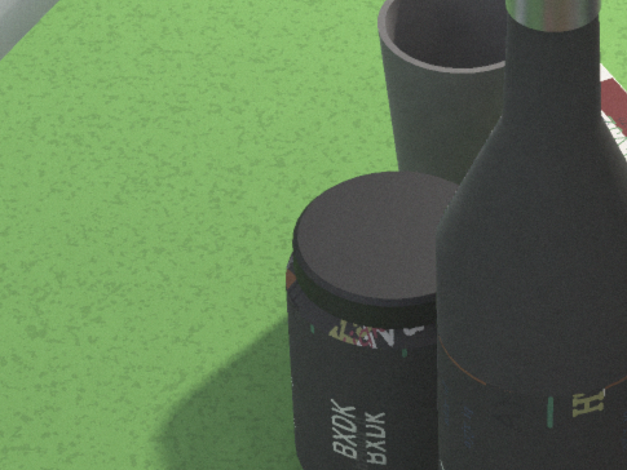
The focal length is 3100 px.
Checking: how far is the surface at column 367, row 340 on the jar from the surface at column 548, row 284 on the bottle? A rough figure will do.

15 cm.

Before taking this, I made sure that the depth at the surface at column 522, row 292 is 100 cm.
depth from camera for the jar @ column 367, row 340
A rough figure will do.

113 cm.

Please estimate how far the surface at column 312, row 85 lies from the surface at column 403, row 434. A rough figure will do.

28 cm.

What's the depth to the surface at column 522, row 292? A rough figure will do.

100 cm.

